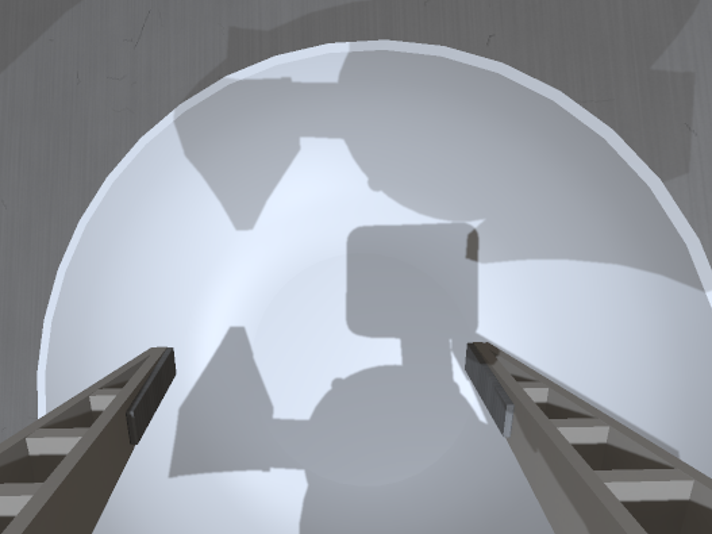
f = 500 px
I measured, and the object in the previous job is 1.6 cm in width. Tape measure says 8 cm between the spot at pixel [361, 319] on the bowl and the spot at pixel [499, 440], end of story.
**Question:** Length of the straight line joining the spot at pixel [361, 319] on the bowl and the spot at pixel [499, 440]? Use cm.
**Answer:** 8

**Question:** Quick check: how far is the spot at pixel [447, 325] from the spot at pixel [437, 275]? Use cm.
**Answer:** 2.3

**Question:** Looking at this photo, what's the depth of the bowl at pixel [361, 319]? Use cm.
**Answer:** 23.7

